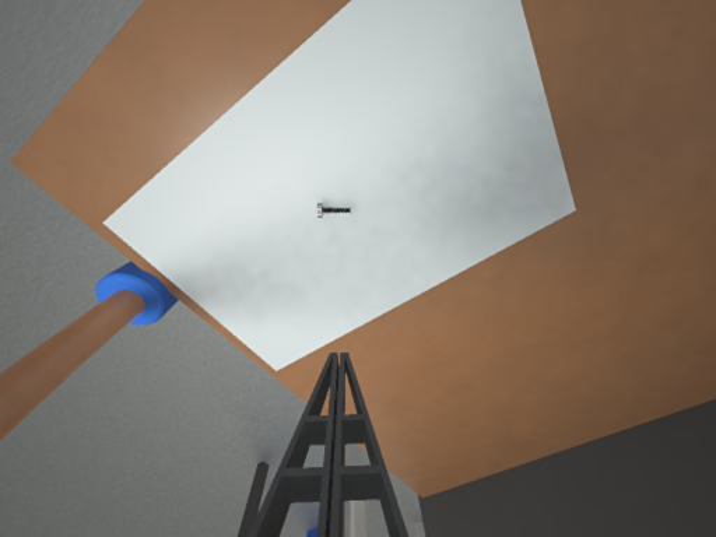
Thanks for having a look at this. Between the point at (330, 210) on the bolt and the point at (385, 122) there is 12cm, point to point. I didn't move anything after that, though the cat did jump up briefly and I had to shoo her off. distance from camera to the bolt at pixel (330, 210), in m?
0.332m
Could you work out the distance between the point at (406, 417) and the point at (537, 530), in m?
0.378m
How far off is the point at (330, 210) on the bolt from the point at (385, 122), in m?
0.12m
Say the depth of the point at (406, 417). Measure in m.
0.554m
